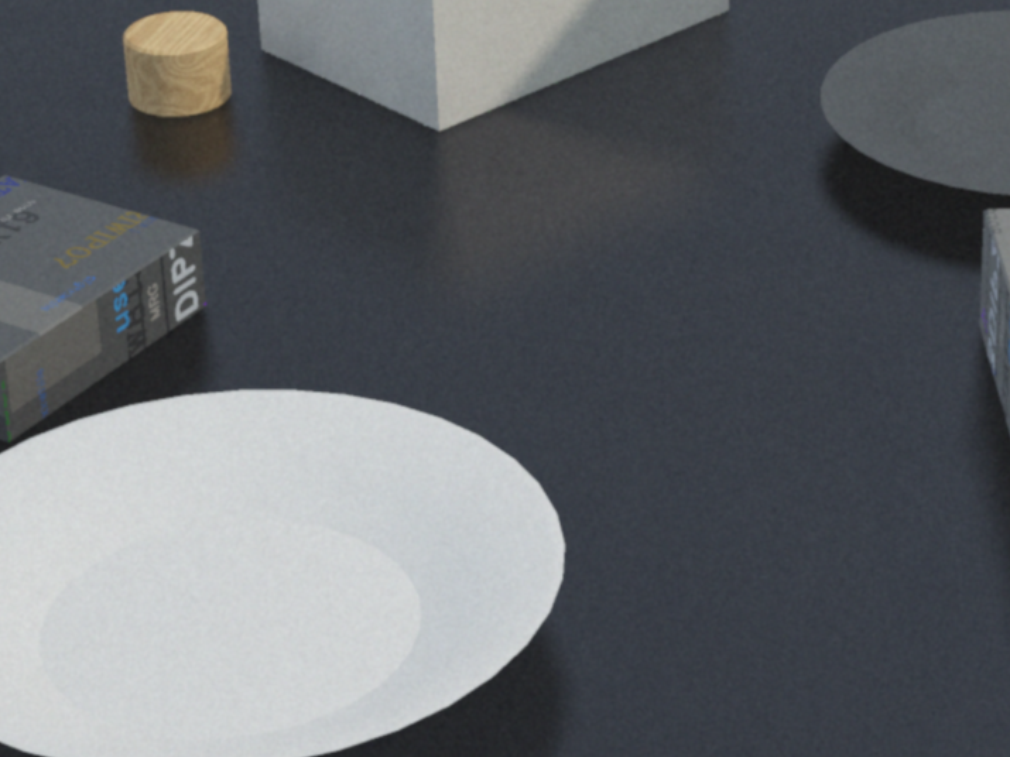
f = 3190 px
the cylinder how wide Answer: approximately 3.5 centimeters
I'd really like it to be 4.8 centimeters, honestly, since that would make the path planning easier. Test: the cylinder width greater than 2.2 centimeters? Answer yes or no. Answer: yes
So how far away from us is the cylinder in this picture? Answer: approximately 109.4 centimeters
